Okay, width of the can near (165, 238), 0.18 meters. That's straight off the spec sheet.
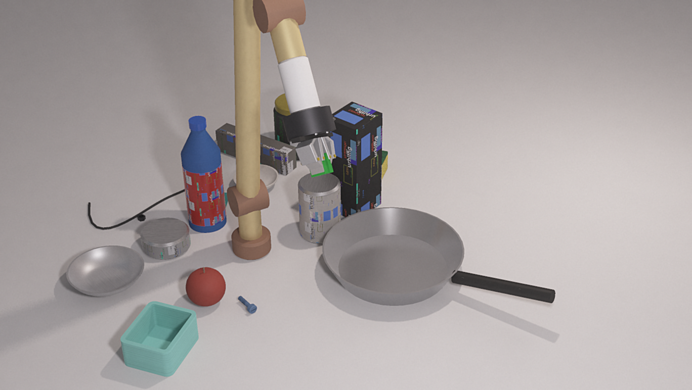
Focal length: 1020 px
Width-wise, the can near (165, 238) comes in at 0.18 meters.
